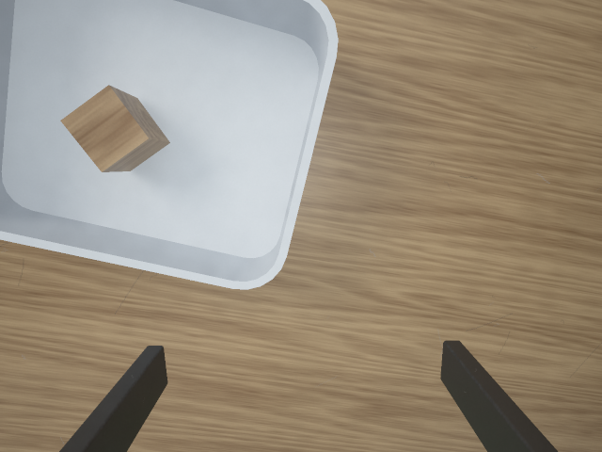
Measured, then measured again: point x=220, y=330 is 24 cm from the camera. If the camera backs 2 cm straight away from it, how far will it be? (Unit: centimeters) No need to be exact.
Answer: 26 cm
